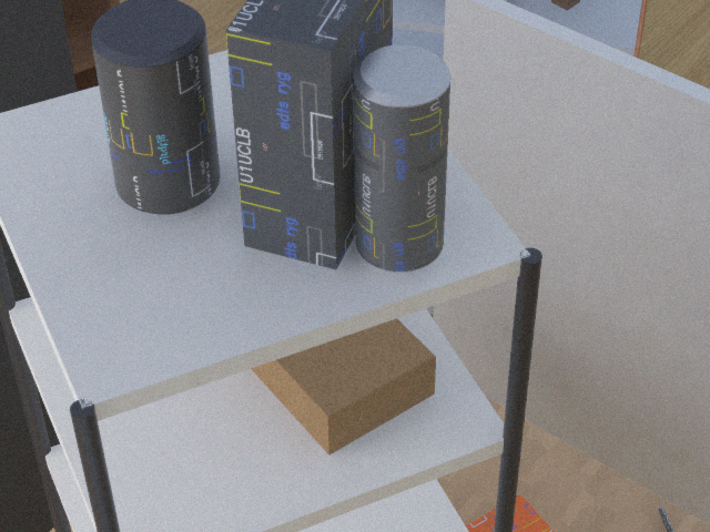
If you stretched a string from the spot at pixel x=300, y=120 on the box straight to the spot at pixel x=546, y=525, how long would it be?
About 619 mm
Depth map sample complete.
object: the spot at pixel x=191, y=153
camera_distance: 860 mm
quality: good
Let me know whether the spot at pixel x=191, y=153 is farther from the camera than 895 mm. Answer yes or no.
No
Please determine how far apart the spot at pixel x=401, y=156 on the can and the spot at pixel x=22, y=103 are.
About 869 mm
